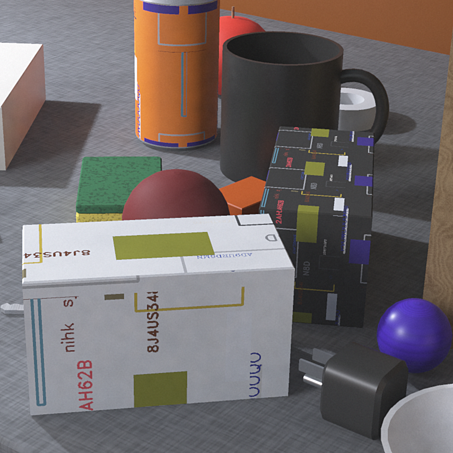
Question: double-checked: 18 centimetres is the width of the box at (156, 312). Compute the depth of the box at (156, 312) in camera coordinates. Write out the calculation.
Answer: True size = 18.0 cm (from the question)
Edge pixels: (24, 320), (292, 307)
Size in the image = sqrt((292 - 24)**2 + (320 - 307)**2) = 268 px
Focal length ~ 1120 px
Distance = focal length * true size / size in the image = 1120 * 18.0 / 268 = 75.2 cm
